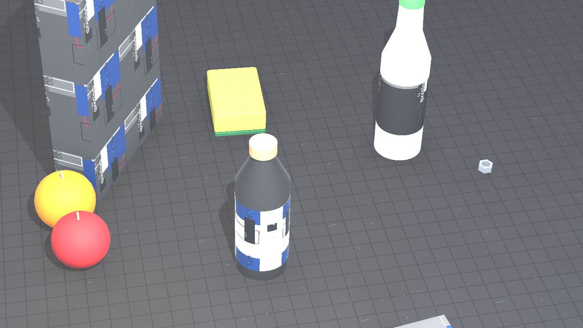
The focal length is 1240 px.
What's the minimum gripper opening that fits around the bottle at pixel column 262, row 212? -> 0.06 m
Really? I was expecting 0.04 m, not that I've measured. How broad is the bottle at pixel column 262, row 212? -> 0.06 m
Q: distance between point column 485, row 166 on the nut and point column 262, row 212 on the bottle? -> 0.36 m
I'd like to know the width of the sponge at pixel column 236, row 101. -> 0.07 m
